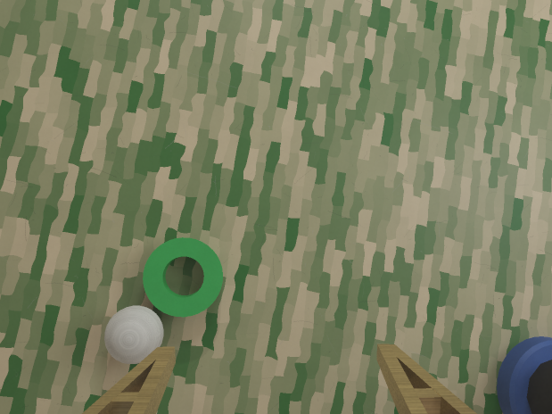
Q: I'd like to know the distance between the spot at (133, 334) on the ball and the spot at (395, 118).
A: 28.6 centimetres
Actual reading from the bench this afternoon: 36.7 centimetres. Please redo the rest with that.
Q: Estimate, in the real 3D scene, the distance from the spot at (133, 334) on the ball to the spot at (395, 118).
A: 36.7 centimetres
